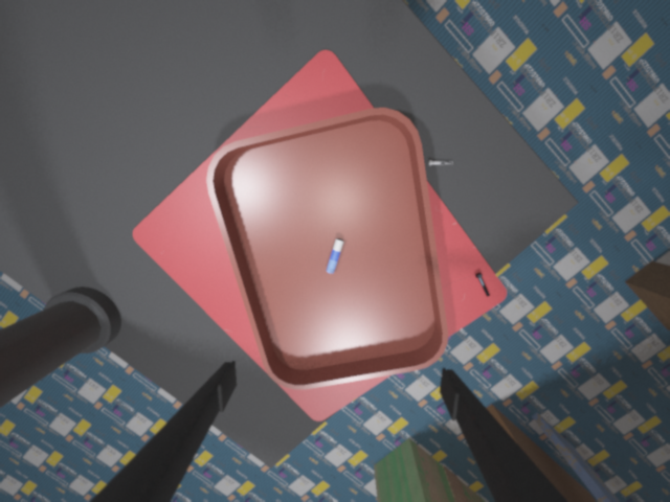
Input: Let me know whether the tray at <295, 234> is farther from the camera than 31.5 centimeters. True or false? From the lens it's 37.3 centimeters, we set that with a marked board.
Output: true
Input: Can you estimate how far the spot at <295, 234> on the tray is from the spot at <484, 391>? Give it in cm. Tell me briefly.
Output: I get 160.1 centimeters.
